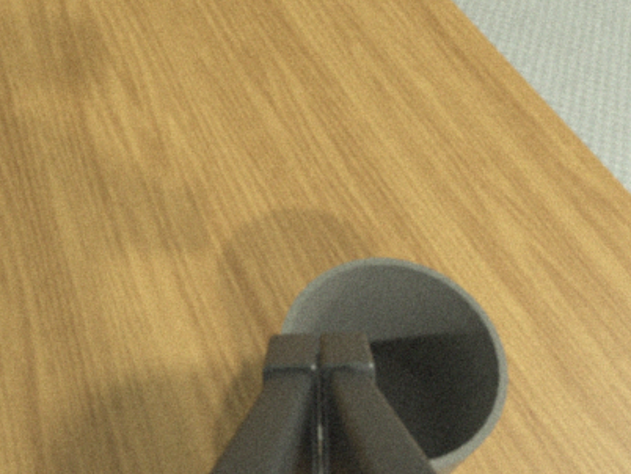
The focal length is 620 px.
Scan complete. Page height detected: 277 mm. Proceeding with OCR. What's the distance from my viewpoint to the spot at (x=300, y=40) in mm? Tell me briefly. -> 425 mm from the camera.
